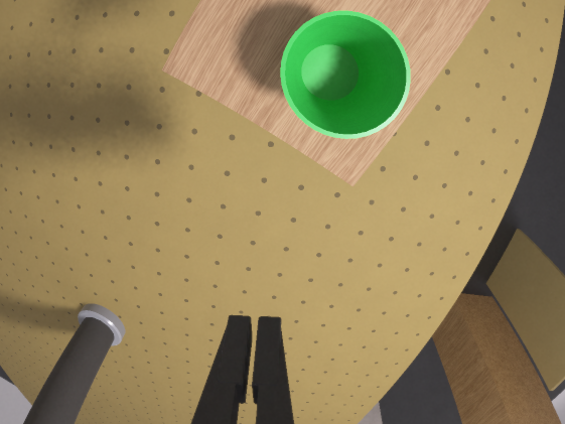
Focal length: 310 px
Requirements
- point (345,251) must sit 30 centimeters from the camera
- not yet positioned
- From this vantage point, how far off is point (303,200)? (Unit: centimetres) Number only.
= 33.3
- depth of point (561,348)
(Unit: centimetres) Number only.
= 84.8
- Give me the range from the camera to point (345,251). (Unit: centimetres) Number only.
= 36.1
